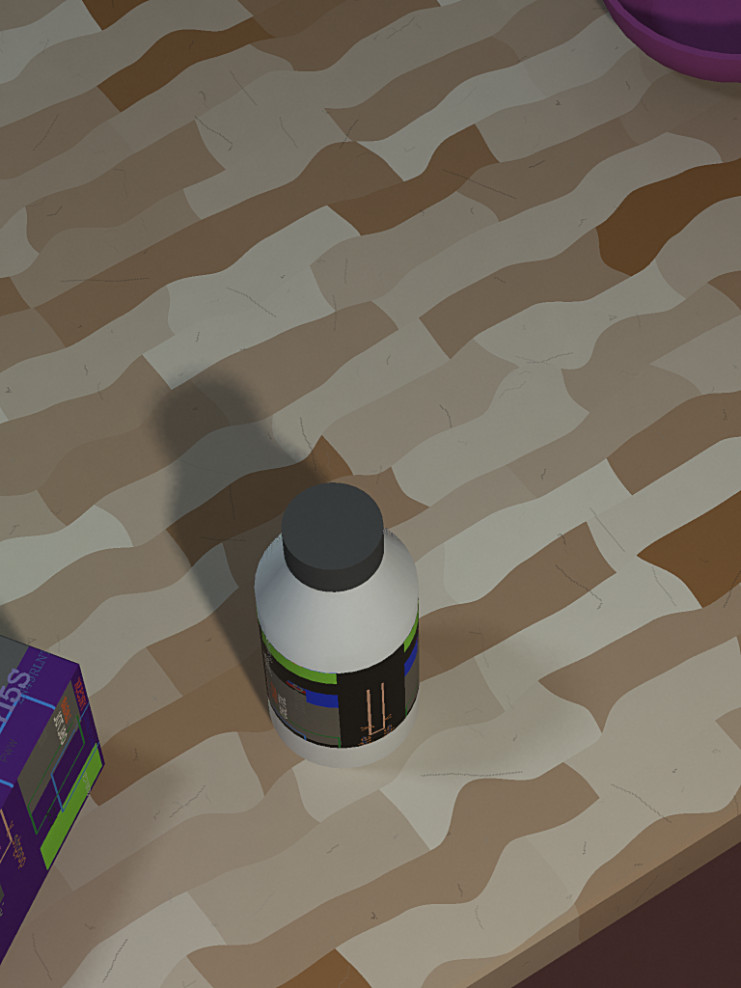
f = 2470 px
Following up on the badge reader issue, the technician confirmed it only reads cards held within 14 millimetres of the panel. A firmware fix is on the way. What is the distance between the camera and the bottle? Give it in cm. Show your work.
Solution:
Physical span ≈ 4.9 cm
Edge pixels: (258, 626), (417, 623)
Apparent span = √((417 - 258)² + (626 - 623)²) = 159 px
Distance from the camera = focal length × physical span / apparent span = 2470 × 4.9 / 159 = 76.1 cm
